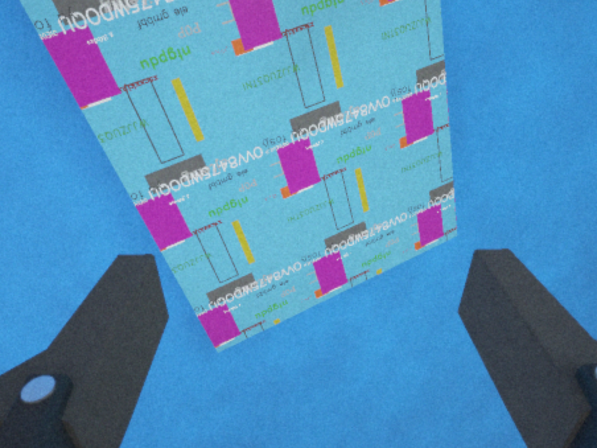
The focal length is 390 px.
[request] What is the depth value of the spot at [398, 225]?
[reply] ~22.4 cm.
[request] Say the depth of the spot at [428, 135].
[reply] ~20.6 cm.
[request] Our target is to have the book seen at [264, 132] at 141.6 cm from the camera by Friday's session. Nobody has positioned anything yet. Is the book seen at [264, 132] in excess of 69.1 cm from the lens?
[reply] No.
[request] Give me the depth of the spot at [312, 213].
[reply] ~20.1 cm.
